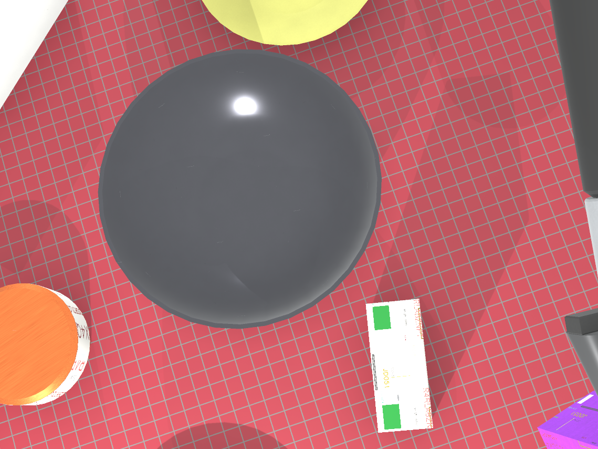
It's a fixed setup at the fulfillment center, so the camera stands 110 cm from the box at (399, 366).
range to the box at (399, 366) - 110 cm
